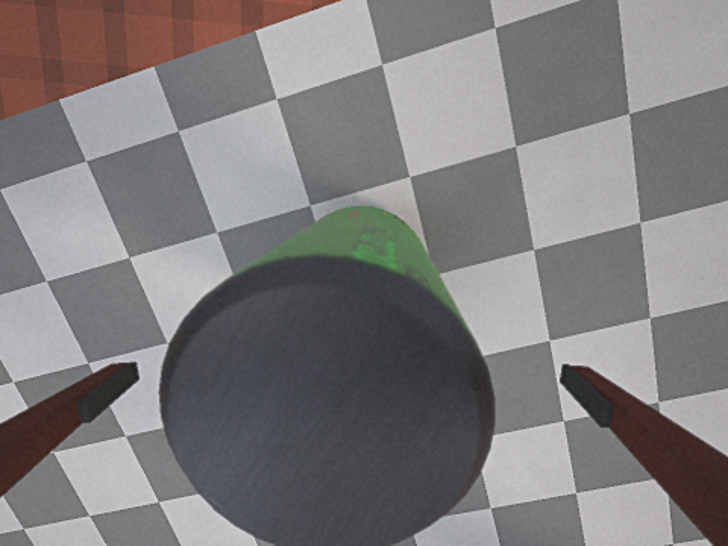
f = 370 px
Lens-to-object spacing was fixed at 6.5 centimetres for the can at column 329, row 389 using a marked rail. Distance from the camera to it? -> 6.5 centimetres.
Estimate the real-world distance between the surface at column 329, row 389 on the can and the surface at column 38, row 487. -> 28.4 centimetres.
